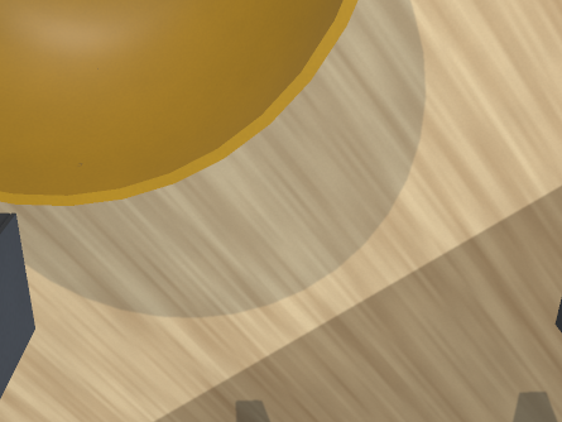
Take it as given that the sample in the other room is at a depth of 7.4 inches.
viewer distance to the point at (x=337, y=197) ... 9 inches
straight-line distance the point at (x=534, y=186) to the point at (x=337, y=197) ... 3 inches
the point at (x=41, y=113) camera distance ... 7 inches
